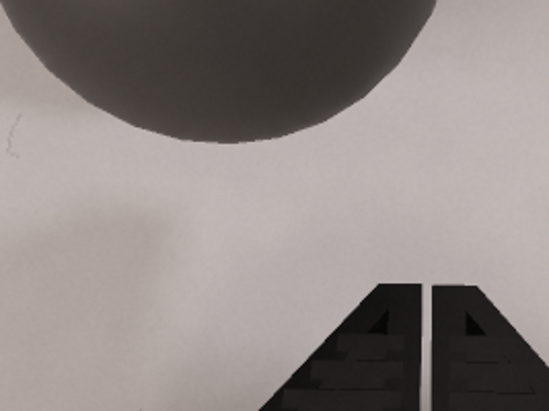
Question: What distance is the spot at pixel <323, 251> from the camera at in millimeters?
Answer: Approx. 191 millimetres.

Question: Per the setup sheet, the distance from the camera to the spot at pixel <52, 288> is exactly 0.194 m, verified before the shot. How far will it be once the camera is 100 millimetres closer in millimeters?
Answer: 94 millimetres.

